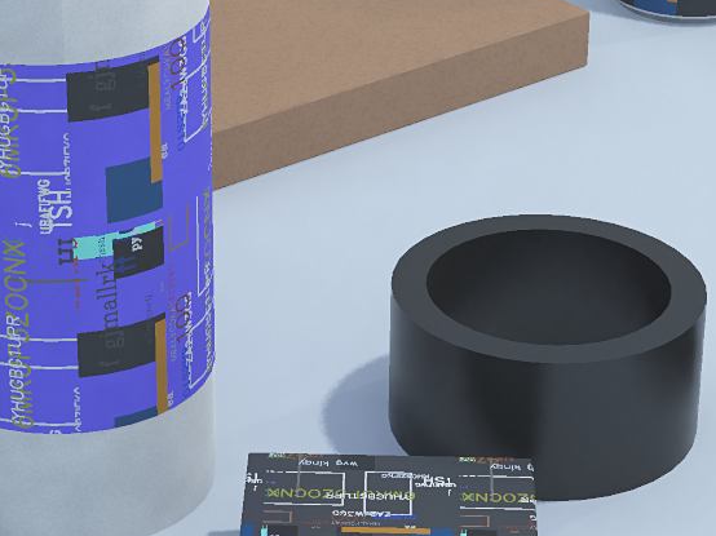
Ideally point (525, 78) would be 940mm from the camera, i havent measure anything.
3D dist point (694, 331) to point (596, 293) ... 64mm
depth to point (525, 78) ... 1097mm
